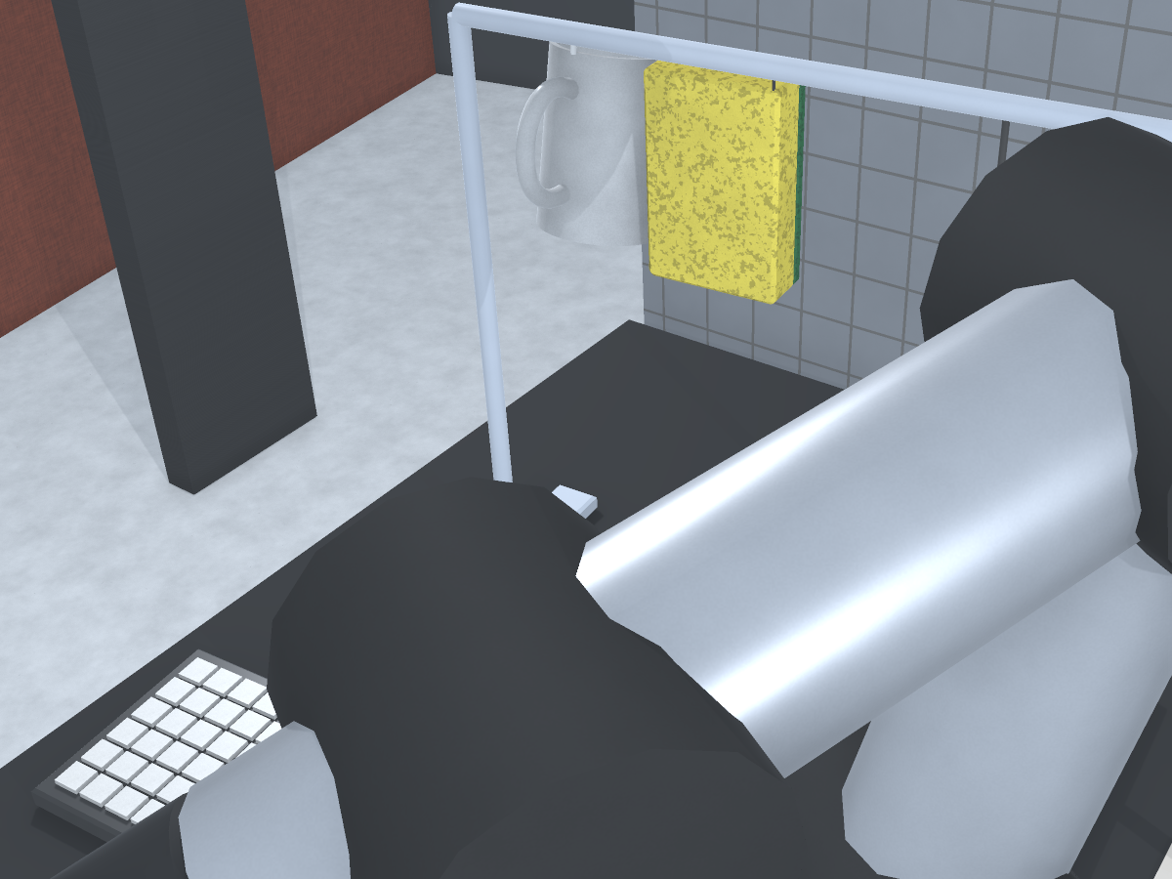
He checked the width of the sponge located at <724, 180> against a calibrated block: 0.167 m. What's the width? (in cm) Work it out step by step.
Real span = 16.7 cm (given)
No estimate is needed, so the answer is 16.7 cm.
